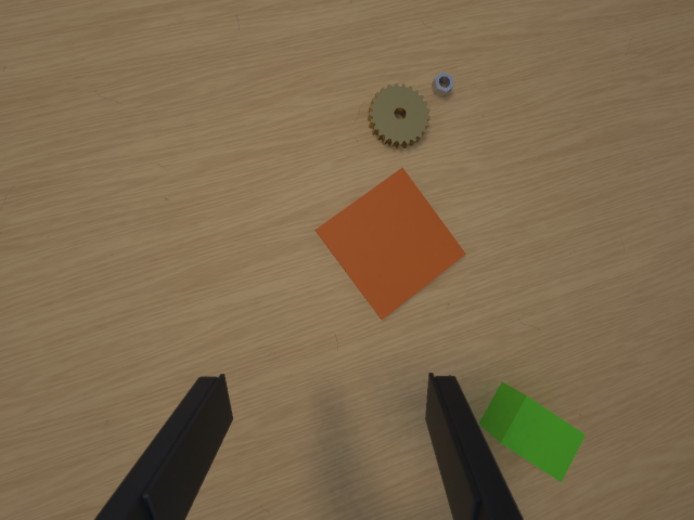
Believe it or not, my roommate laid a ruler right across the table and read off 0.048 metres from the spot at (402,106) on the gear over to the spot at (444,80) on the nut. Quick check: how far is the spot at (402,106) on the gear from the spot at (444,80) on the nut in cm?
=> 4.8 centimetres
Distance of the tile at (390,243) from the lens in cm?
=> The camera is 23.1 centimetres from the tile at (390,243).
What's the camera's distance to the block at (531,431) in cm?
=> Depth: 20.9 centimetres.
